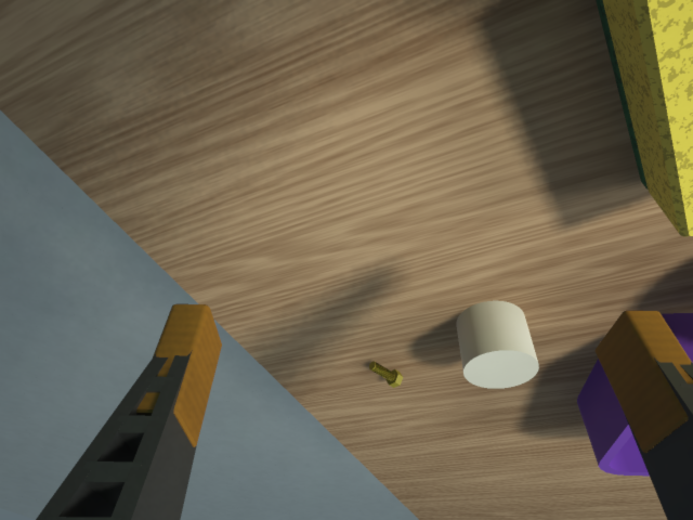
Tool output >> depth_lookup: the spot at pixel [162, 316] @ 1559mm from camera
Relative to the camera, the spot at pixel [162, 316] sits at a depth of 1559mm.
